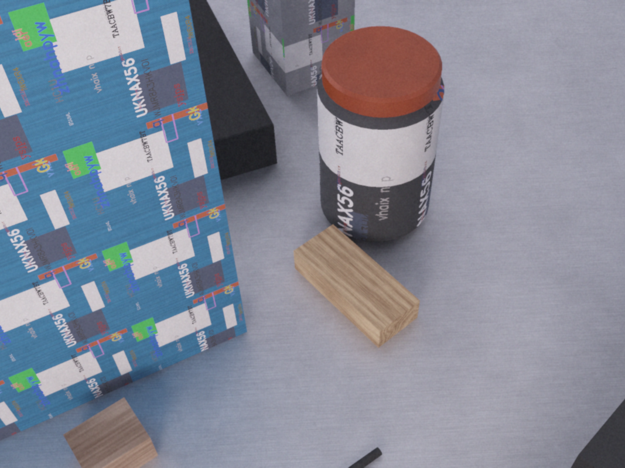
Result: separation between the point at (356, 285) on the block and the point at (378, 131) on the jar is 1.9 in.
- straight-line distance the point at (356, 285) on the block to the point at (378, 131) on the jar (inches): 1.9
